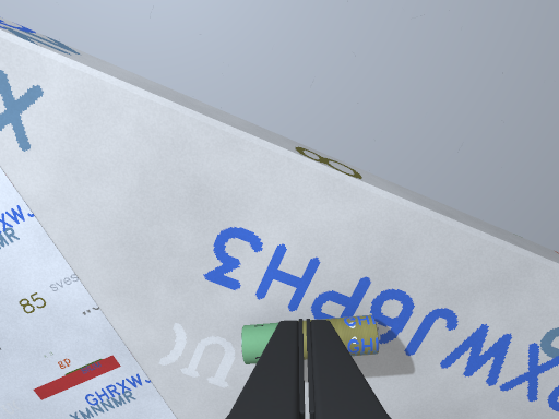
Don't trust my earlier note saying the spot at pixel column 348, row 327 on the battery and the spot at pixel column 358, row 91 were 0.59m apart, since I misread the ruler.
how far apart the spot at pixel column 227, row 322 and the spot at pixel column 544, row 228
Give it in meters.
about 0.855m

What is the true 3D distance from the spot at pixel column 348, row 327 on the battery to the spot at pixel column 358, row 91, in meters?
about 0.666m

